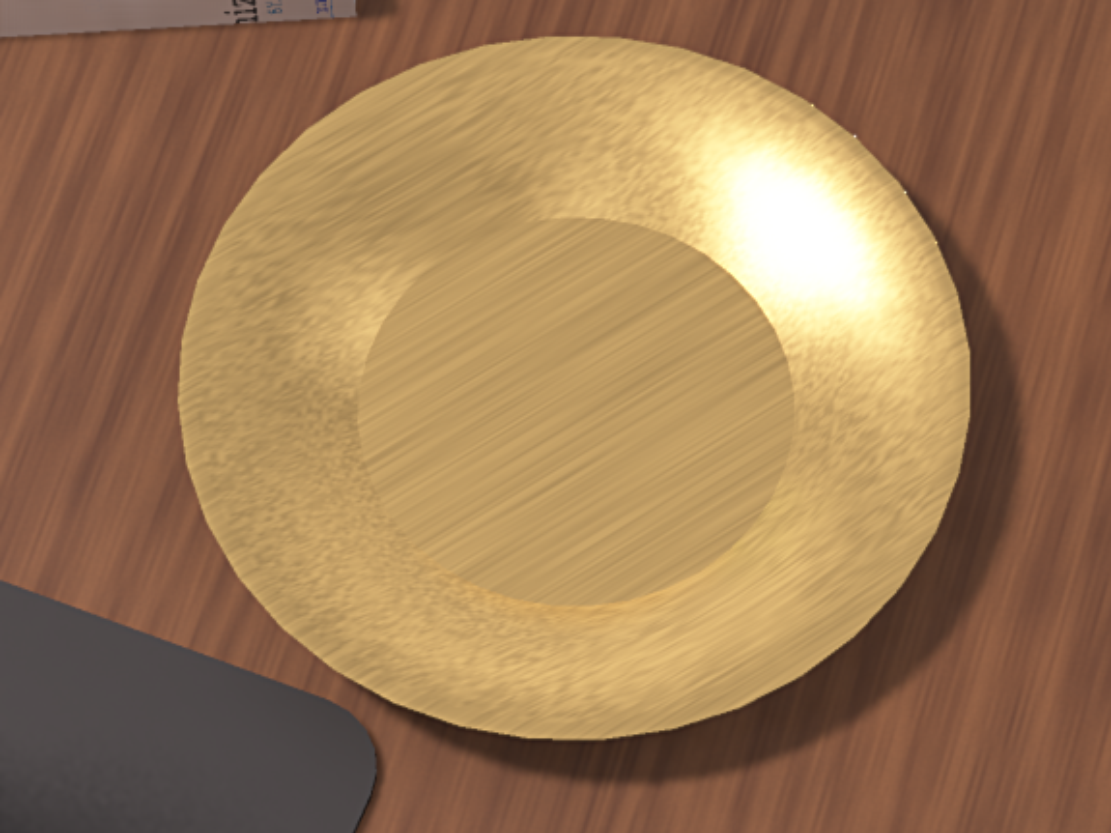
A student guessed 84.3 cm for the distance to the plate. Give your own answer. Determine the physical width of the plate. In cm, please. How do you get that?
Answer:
Depth: about 95.0 cm
Edge pixels: (180, 388), (968, 388)
Apparent size = 968 - 180 = 788 px
Focal length: about 5270 px
True size = depth * apparent size / focal length = 95.0 * 788 / 5270 = 14.2 cm
